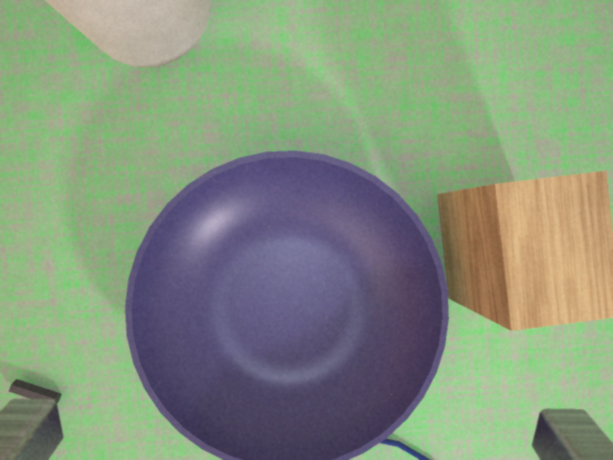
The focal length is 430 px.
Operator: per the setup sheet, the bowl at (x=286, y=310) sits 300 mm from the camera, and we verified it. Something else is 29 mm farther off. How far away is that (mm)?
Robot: 329
